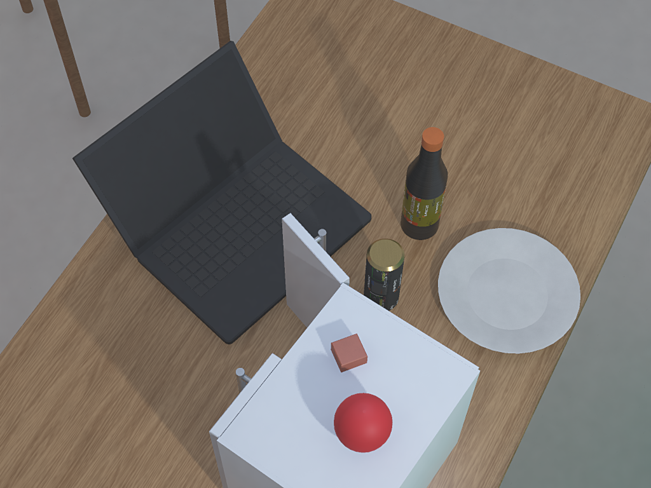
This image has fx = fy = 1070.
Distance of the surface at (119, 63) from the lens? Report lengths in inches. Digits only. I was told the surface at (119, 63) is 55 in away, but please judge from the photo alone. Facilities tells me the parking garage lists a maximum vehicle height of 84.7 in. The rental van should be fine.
105.2
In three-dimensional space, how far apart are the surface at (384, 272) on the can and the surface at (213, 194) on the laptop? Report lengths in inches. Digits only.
13.6
